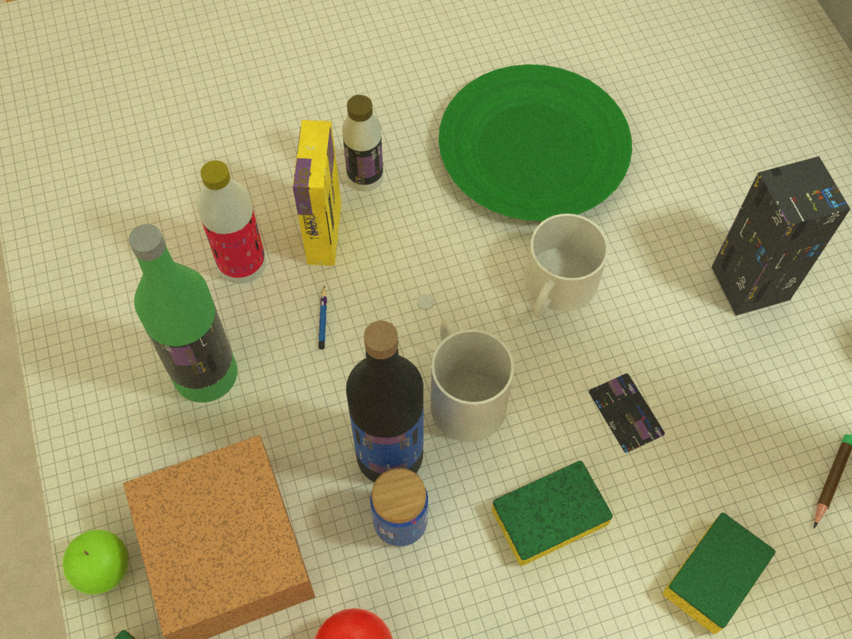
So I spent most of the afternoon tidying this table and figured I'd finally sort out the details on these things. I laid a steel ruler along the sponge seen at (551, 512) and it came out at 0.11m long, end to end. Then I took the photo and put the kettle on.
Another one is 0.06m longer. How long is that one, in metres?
It works out to 0.17m.
